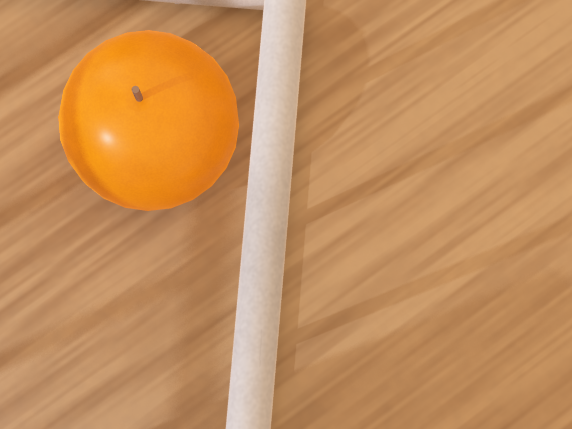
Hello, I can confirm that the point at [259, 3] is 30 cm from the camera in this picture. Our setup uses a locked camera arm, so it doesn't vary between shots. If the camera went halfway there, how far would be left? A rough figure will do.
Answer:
15 cm.
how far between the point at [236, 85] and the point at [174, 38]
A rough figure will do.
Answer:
4 cm.
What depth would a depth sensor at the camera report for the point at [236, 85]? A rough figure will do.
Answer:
30 cm.
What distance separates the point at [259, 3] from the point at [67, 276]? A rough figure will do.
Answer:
10 cm.
